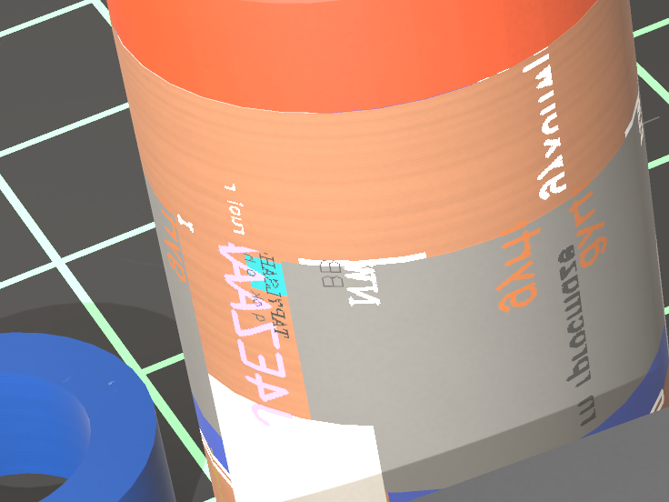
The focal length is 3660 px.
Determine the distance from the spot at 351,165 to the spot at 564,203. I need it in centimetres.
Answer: 3cm
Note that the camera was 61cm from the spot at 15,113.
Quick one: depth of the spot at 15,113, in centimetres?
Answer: 61cm
